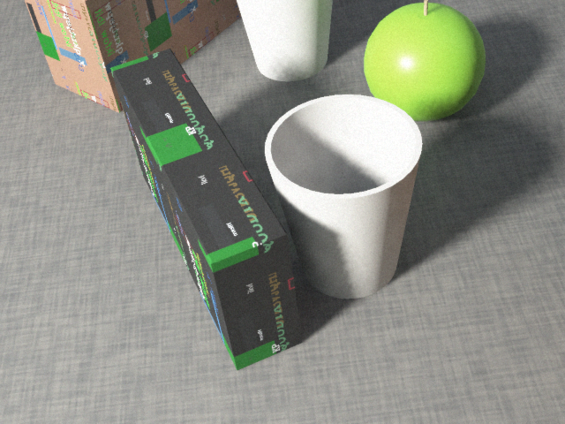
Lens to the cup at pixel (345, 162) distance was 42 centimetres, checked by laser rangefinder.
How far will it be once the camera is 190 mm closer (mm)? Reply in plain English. It works out to 230 mm.
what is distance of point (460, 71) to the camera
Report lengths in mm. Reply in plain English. 463 mm.
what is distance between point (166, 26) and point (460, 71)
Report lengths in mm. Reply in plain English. I get 205 mm.
